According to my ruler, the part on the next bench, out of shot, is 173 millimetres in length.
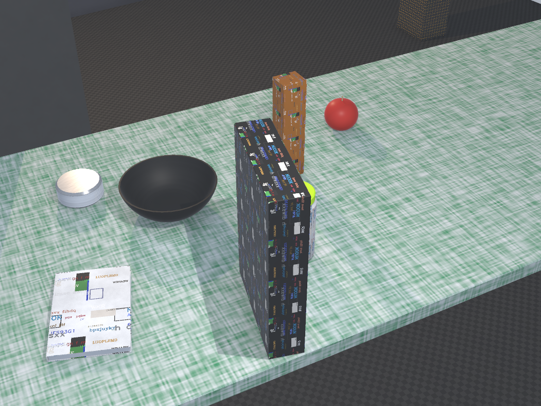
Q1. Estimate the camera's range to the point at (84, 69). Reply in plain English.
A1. The range from the camera to the point at (84, 69) is 3325 millimetres.

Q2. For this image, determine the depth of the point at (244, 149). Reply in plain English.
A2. The camera is separated from the point at (244, 149) by 932 millimetres.

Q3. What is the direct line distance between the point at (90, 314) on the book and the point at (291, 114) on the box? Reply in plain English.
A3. The 3D distance between the point at (90, 314) on the book and the point at (291, 114) on the box comes to 498 millimetres.

